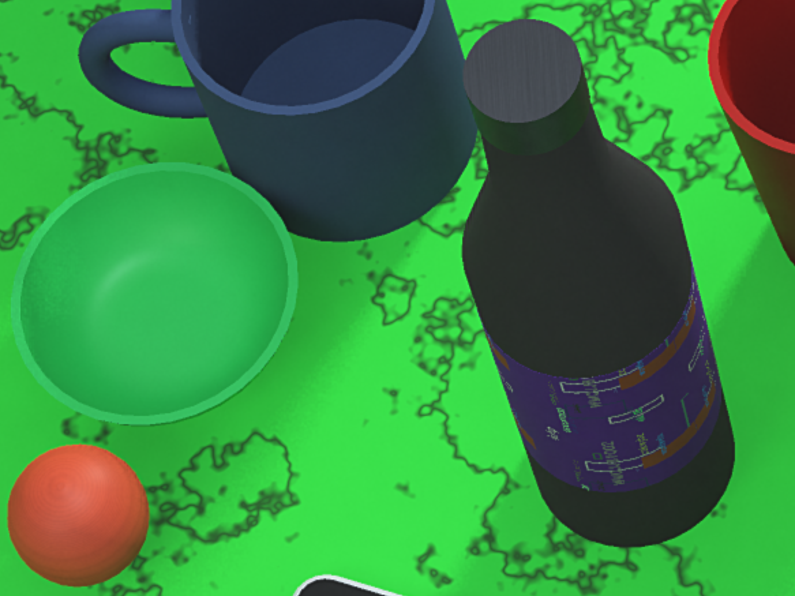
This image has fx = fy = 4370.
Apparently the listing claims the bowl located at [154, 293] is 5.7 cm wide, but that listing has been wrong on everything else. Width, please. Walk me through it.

Depth ≈ 133.3 cm
Edge pixels: (23, 360), (285, 229)
Span in the image = sqrt((285 - 23)^2 + (360 - 229)^2) = 293 px
Actual span = depth * span in the image / focal length = 133.3 * 293 / 4370 = 8.9 cm
